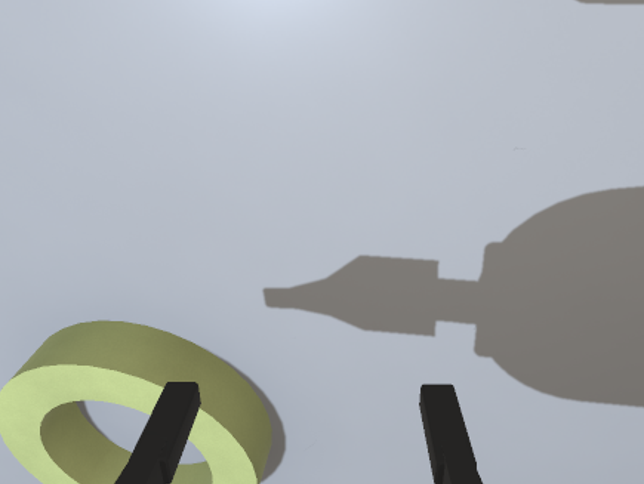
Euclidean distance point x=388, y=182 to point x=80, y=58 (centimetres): 9.5
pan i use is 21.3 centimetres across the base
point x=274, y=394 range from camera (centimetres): 21
